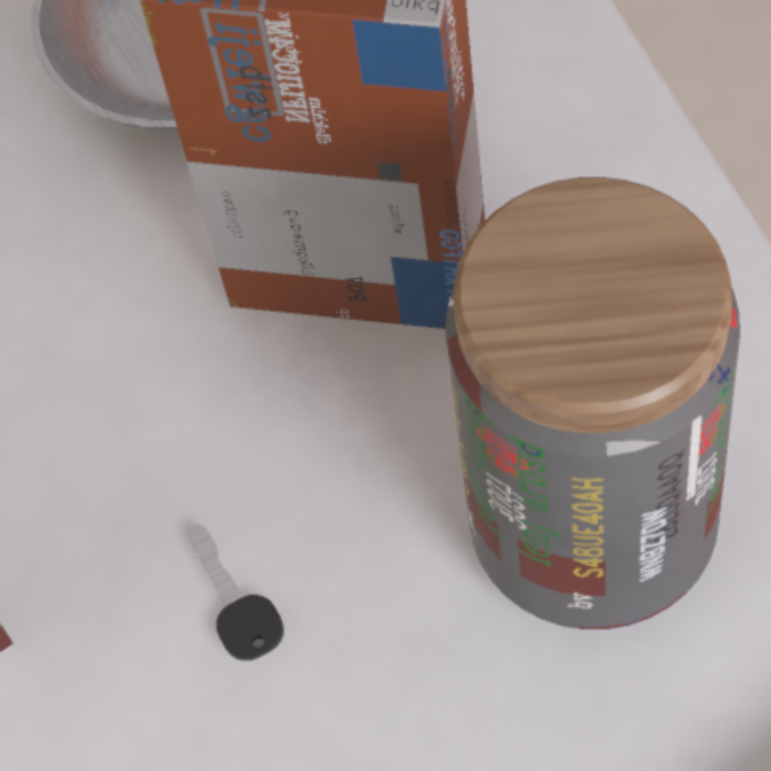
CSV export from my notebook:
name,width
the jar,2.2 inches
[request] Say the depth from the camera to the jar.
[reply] 16 inches.
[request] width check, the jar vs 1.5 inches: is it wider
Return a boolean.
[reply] True
